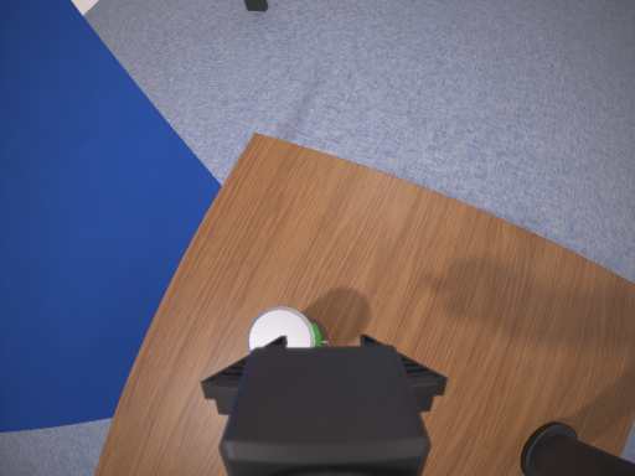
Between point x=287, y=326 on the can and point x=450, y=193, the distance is 44.7 inches.
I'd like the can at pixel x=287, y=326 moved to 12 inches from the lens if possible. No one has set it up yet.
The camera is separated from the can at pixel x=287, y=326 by 11.3 inches.
